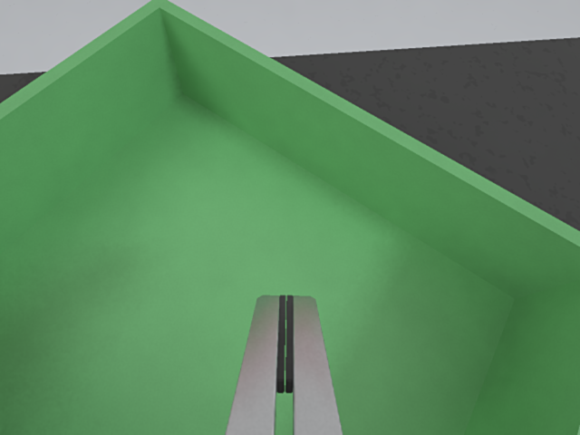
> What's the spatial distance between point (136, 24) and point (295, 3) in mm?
1289 mm.
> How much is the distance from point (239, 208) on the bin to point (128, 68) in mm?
89 mm.
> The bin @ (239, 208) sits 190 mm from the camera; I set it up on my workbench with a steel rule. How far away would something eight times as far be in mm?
1520 mm.
